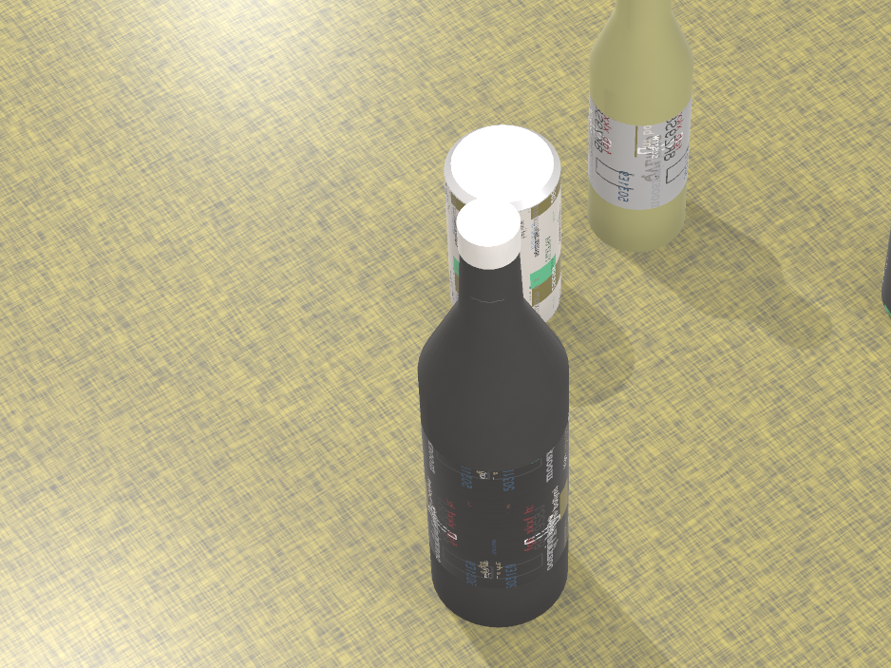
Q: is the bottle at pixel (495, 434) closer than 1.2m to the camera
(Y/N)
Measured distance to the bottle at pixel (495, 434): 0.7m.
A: Y
